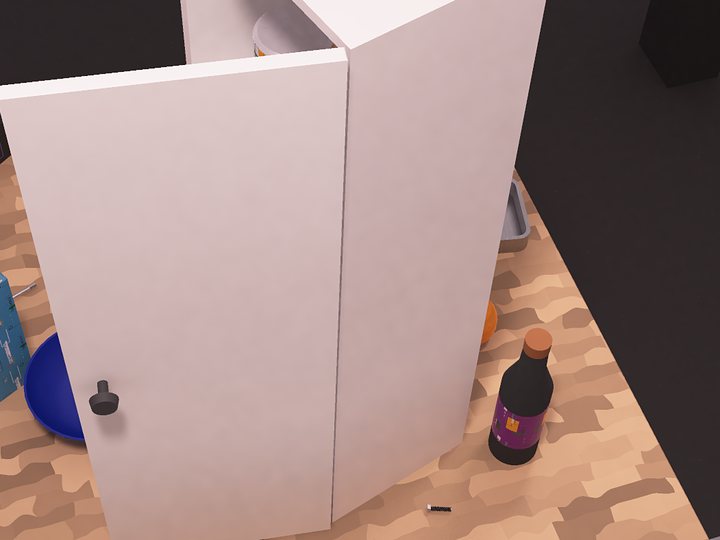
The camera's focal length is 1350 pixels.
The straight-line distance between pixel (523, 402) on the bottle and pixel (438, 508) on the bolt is 17.5 cm.
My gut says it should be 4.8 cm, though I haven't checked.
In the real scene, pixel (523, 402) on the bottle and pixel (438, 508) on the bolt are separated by 17.5 cm, point to point.
